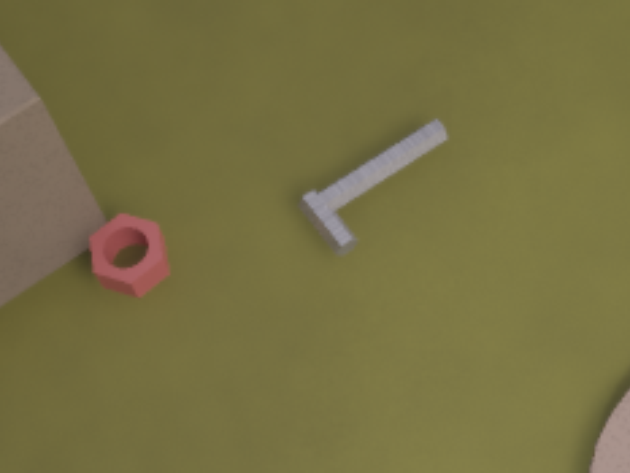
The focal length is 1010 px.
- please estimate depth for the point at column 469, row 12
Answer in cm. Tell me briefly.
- 31.7 cm, roughly.
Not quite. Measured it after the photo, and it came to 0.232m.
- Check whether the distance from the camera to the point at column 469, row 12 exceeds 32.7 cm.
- nope
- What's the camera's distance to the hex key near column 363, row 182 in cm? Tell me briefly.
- 20.9 cm.
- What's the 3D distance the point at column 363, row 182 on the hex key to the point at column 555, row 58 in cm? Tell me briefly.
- Straight line: 5.3 cm.
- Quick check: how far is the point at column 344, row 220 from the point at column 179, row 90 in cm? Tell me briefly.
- 5 cm
